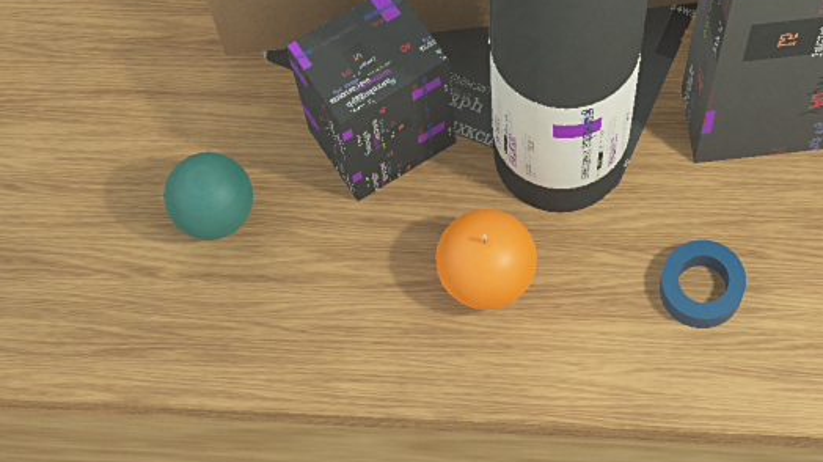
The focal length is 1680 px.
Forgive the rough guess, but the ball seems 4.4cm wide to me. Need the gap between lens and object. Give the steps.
True size ≈ 5.5 cm
Edges: (164, 196), (252, 196)
Size in the image = 252 - 164 = 88 px
Depth = focal length * true size / size in the image = 1680 * 5.5 / 88 = 105.0 cm
